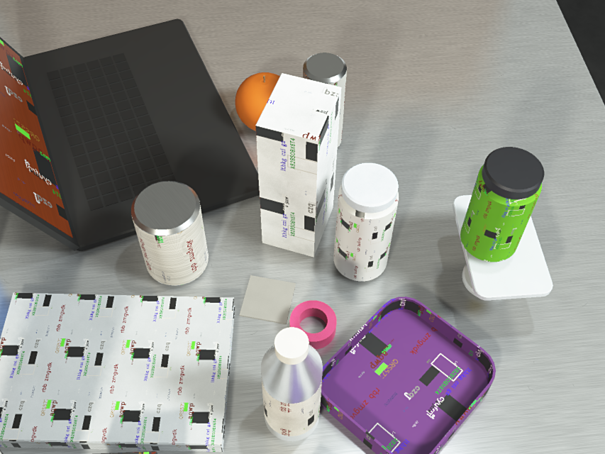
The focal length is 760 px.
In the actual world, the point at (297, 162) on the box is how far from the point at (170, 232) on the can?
15.3 cm.

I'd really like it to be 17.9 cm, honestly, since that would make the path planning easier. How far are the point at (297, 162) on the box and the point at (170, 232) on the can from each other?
15.3 cm.

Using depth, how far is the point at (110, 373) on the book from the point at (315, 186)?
29.2 cm.

